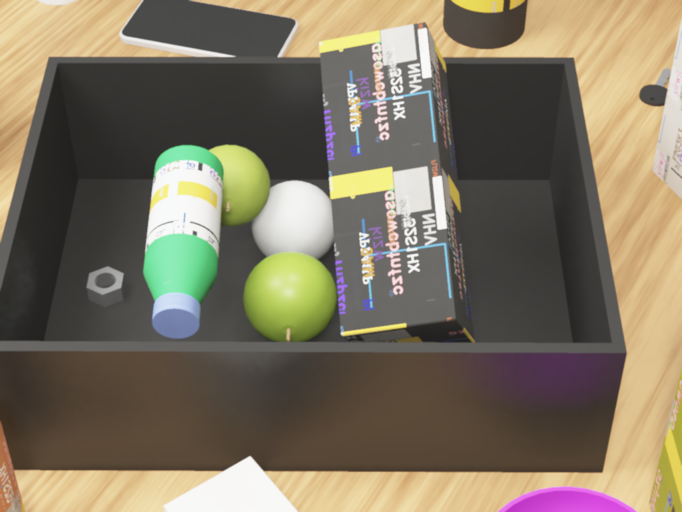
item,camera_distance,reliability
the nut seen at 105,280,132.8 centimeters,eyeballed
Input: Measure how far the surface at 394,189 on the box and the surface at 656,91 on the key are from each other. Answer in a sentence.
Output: I get 42.1 centimeters.
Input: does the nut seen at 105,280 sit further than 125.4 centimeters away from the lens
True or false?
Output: false
